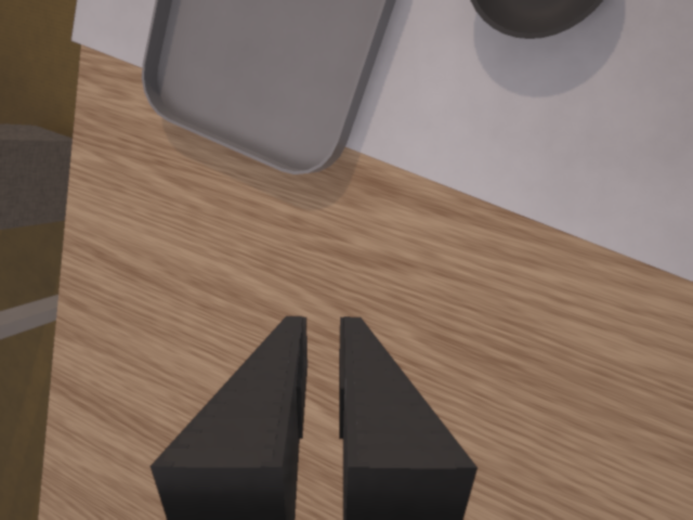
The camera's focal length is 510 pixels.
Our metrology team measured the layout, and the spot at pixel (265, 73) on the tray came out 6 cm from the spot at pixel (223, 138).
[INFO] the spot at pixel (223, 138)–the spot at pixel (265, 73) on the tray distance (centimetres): 6
